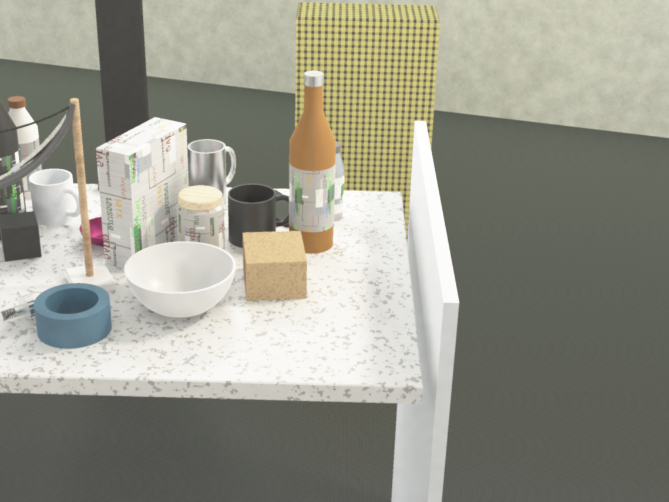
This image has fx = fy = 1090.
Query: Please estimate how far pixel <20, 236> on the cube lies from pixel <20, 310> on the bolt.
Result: ~0.21 m.
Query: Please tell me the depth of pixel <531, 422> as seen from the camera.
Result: ~2.7 m.
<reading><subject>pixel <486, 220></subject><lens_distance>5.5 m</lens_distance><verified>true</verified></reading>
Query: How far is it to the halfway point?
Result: 2.75 m.
